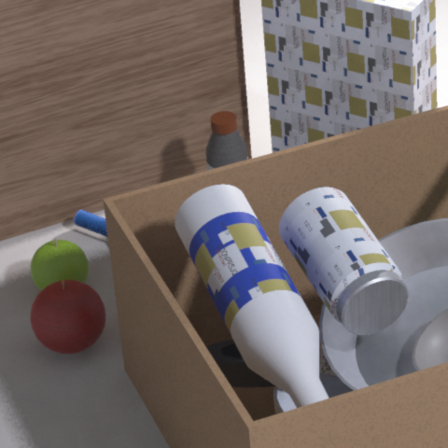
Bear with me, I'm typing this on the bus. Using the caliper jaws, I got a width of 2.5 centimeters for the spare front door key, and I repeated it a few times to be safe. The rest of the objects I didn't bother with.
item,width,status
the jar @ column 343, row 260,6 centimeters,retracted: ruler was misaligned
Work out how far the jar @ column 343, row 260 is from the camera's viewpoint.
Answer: Approx. 205 centimeters
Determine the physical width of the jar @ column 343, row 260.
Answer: Approx. 8 centimeters
